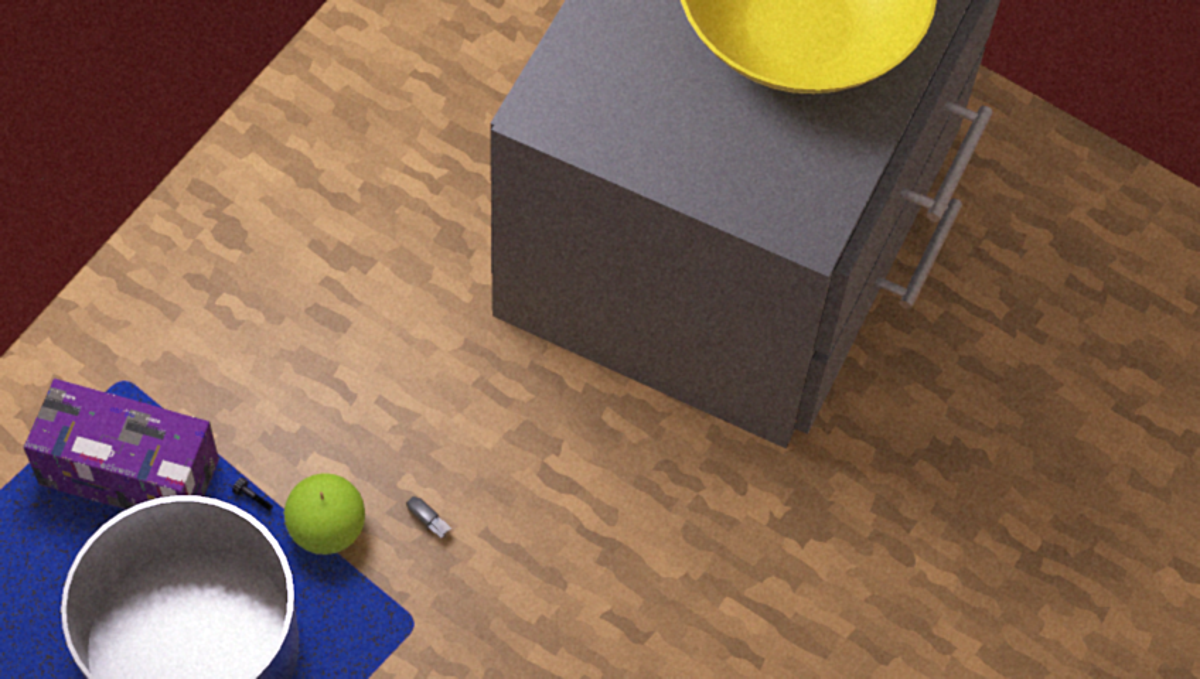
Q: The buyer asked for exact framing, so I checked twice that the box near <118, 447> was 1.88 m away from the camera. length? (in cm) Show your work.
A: Depth ~ 188.0 cm (as stated)
Endpoints: (31, 427), (211, 477)
Size in the image = sqrt((211 - 31)**2 + (477 - 427)**2) = 187 px
Focal length ~ 2400 px
Real size = depth * size in the image / focal length = 188.0 * 187 / 2400 = 14.6 cm
